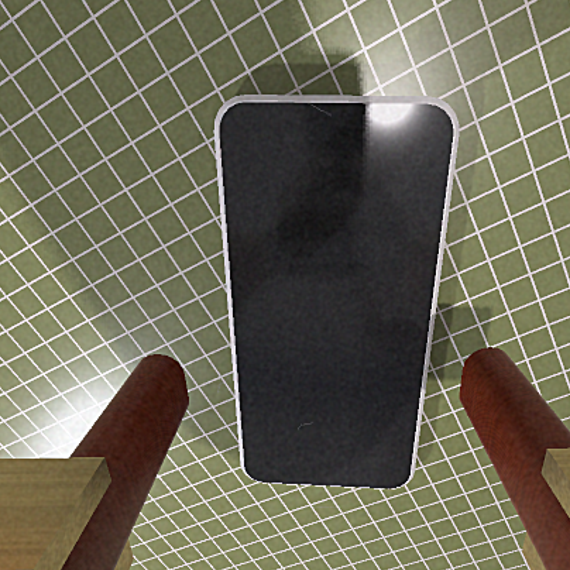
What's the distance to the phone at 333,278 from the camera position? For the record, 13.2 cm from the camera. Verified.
The phone at 333,278 has a depth from the camera of 13.2 cm.
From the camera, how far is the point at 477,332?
Along the camera's viewing axis, the point at 477,332 is 14.1 cm out.
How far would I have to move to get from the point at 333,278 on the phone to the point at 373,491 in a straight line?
A straight line from the point at 333,278 on the phone to the point at 373,491 would be 10.3 cm long.
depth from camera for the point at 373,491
Relative to the camera, the point at 373,491 sits at a depth of 17.4 cm.
